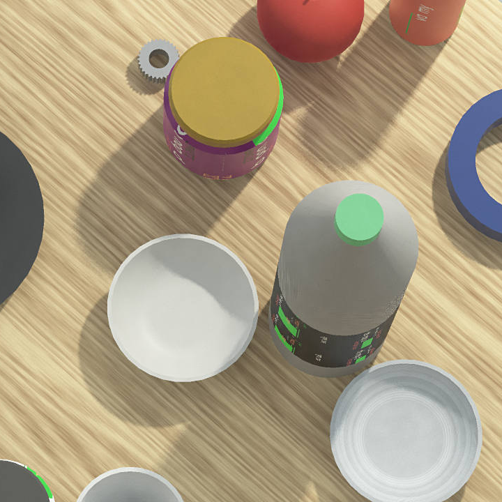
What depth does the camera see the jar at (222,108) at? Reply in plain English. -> I'd say 1.97m.
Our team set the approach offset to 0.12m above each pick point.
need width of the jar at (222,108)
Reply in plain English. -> The jar at (222,108): about 0.09m.
